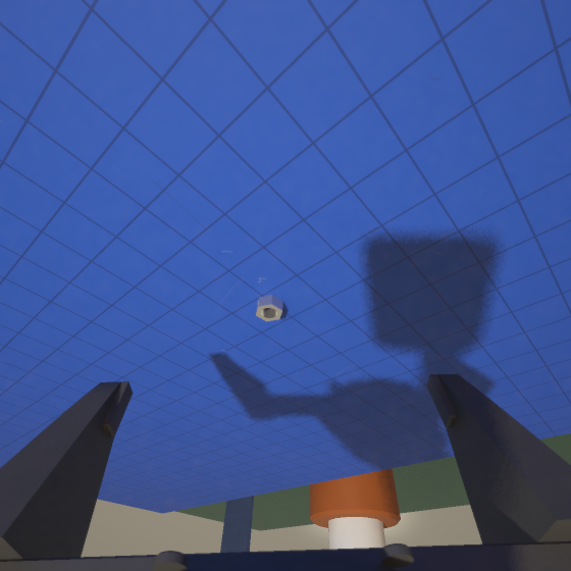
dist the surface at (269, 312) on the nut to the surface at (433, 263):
2.5 inches.
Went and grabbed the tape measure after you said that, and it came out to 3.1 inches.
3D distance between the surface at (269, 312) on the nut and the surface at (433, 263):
3.1 inches.
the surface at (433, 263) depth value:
6 inches.
